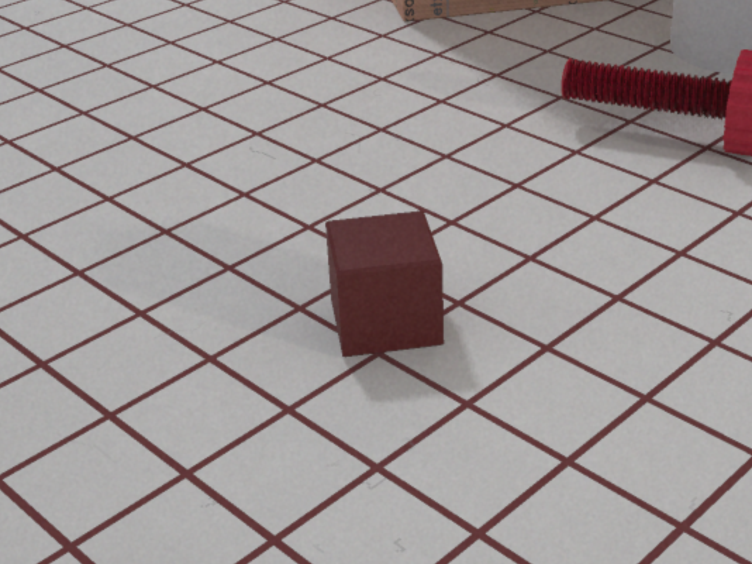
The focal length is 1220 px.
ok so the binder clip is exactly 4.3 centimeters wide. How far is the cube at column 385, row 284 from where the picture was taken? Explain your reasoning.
True size ≈ 3.1 cm
Edges: (331, 289), (440, 277)
Size in pixels = √((440 - 331)² + (289 - 277)²) = 110 px
Depth = focal length · true size / size in pixels = 1220 · 3.1 / 110 = 34.4 cm
